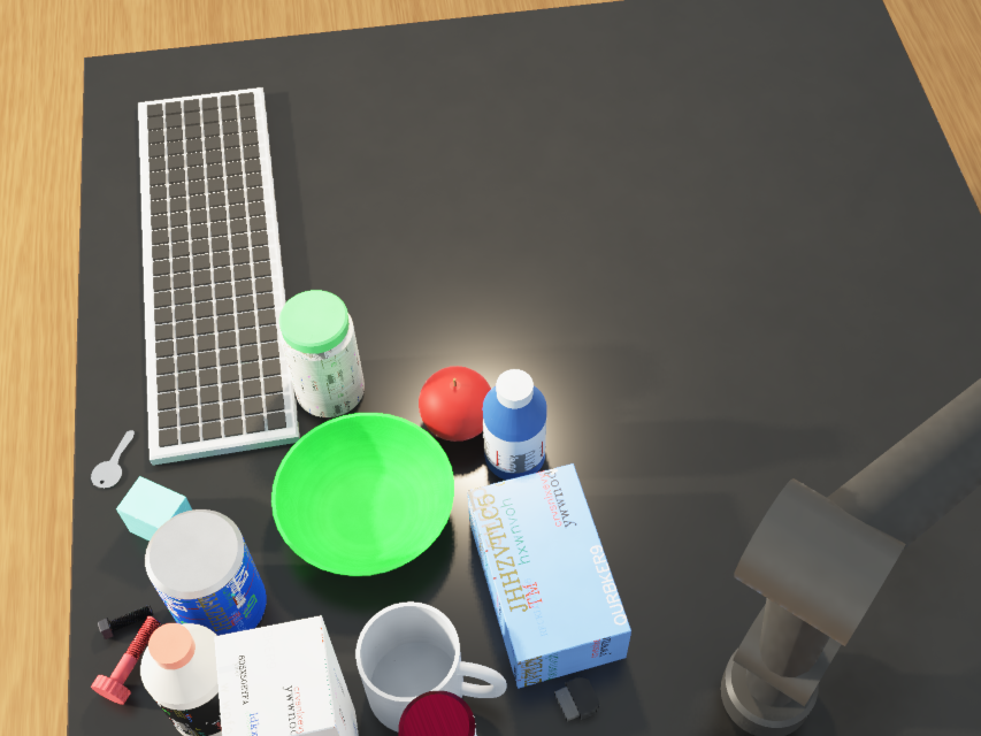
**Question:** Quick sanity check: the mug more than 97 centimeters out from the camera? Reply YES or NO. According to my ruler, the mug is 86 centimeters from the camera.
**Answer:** NO.

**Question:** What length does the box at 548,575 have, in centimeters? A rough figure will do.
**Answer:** Approximately 14 centimeters.

